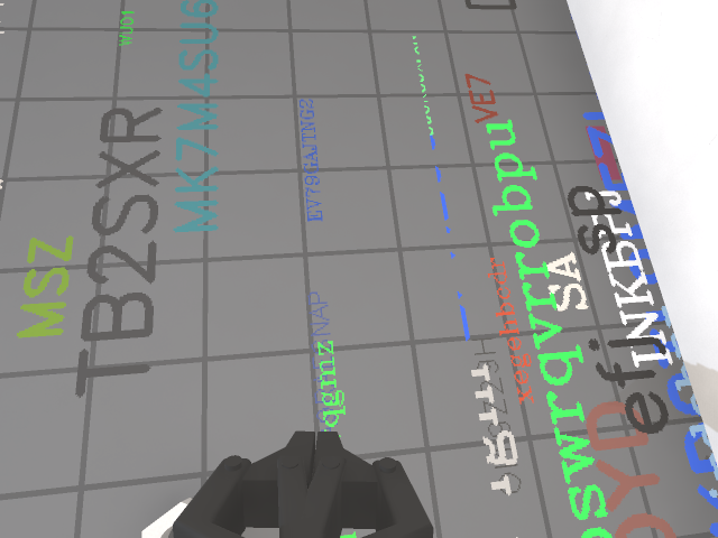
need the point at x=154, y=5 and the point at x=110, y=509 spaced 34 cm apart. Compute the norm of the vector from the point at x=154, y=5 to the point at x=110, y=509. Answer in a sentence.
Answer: Between the point at x=154, y=5 and the point at x=110, y=509, the distance is 24.7 cm.
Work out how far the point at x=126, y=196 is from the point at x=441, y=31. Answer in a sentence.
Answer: A string stretched from the point at x=126, y=196 to the point at x=441, y=31 would measure 19.3 cm.
